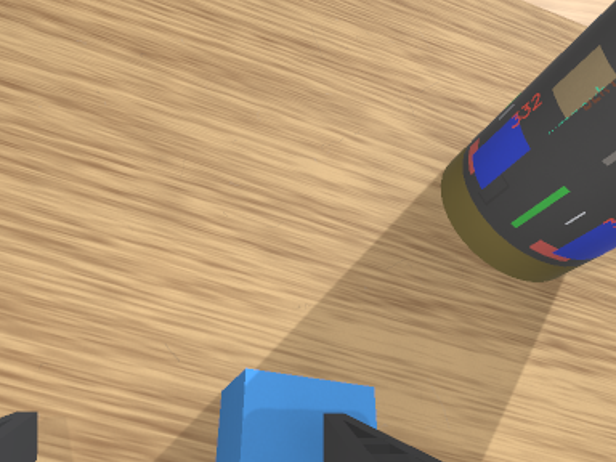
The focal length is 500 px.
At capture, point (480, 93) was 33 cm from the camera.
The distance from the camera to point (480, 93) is 33 cm.
